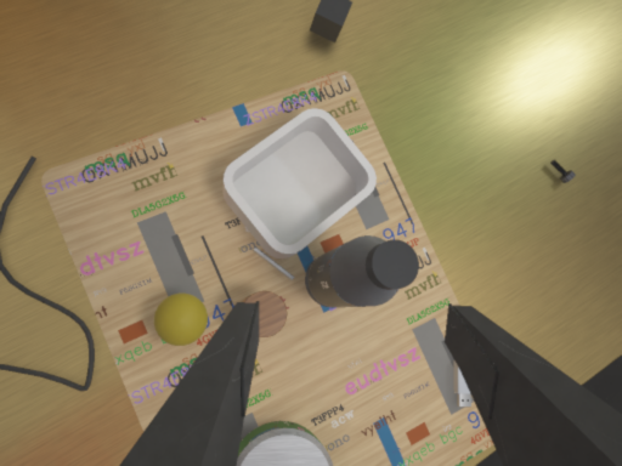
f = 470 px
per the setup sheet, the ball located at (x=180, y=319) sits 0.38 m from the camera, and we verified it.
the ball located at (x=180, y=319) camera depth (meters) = 0.38
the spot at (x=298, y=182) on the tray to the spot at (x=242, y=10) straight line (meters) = 0.191
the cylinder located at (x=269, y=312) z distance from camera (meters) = 0.39
